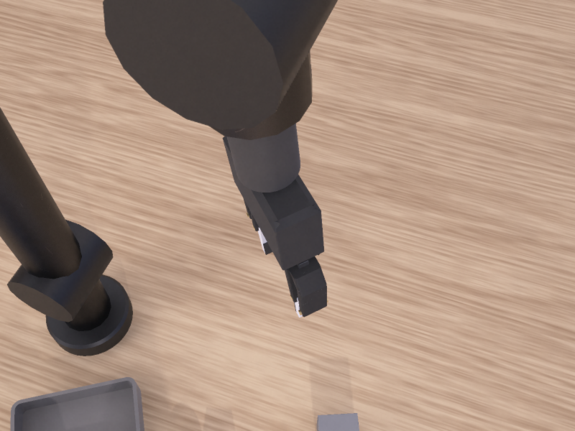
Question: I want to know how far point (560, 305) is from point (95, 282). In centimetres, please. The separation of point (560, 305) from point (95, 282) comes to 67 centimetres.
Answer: 67 centimetres.

